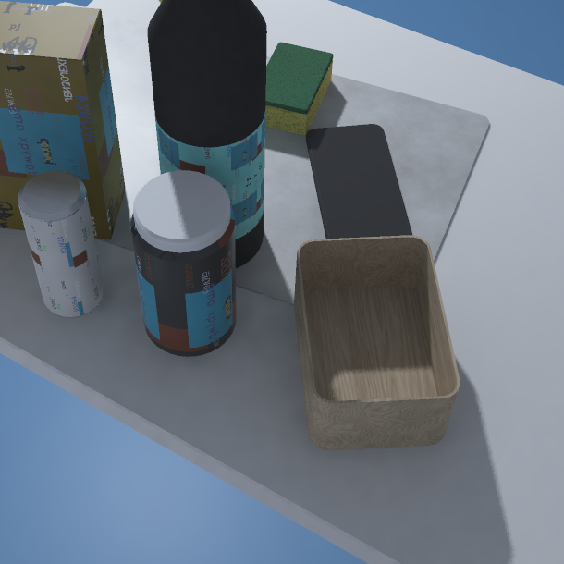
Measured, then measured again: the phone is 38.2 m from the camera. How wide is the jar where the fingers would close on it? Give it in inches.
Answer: 3 in
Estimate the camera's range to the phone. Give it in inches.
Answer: That 38.2 m doesn't fit this picture. I'd estimate 38.2 in.
